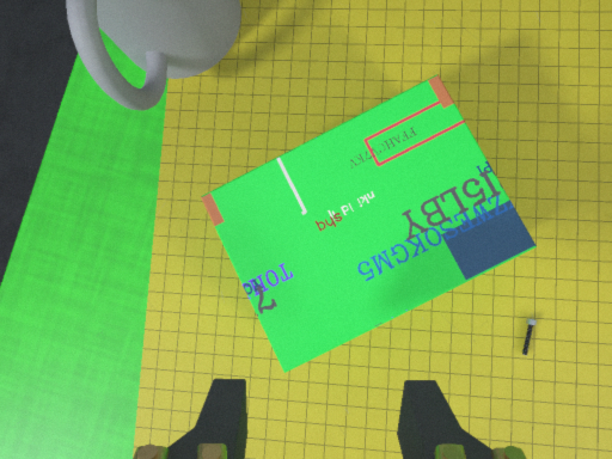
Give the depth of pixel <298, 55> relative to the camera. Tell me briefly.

The scene depth at pixel <298, 55> is 25 cm.

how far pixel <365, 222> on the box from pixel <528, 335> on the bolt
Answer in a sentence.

The straight-line distance between pixel <365, 222> on the box and pixel <528, 335> on the bolt is 11 cm.

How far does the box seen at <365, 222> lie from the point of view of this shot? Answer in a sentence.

Relative to the camera, the box seen at <365, 222> sits at a depth of 19 cm.

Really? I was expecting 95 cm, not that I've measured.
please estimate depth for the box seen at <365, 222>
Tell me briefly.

The box seen at <365, 222> sits 19 cm from the camera.

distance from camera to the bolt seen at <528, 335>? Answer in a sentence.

In camera coordinates, the bolt seen at <528, 335> has a depth of 22 cm.

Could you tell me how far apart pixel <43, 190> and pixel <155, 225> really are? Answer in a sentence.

The vector from pixel <43, 190> to pixel <155, 225> has a length of 7 cm.

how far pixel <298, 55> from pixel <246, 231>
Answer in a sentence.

A string stretched from pixel <298, 55> to pixel <246, 231> would measure 11 cm.

